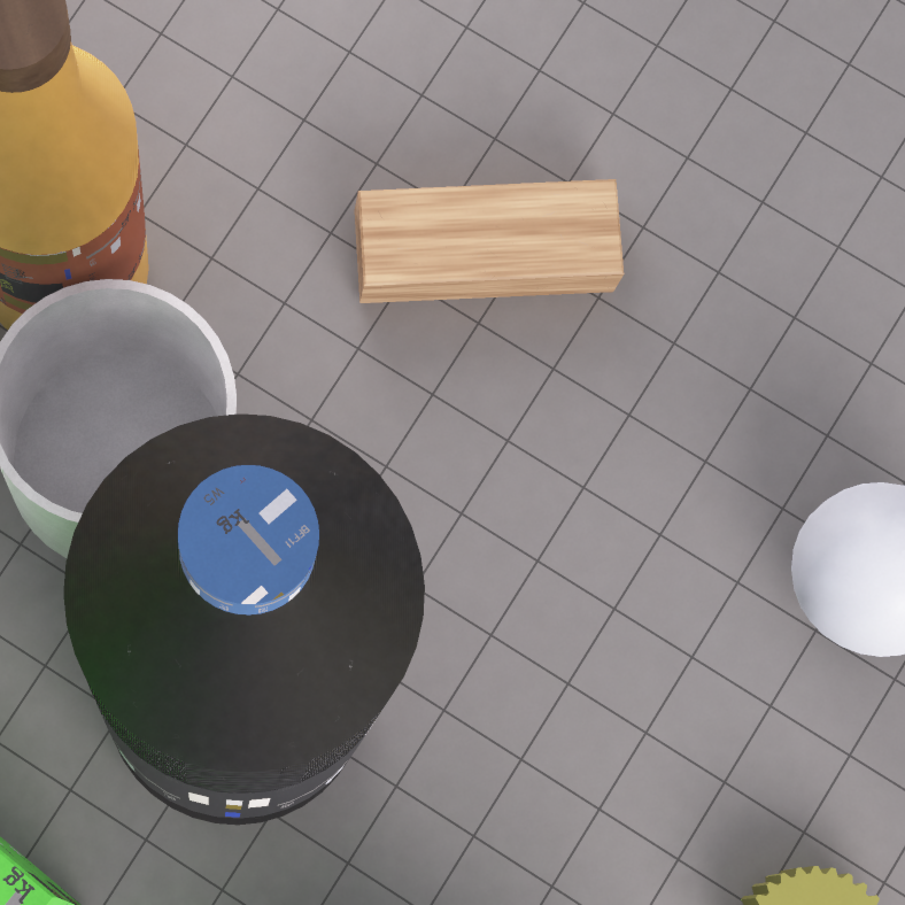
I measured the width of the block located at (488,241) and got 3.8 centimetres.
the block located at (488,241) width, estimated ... 3.8 centimetres
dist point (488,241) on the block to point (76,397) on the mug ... 14.9 centimetres
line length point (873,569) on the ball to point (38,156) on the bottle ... 29.6 centimetres
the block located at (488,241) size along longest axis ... 8.9 centimetres
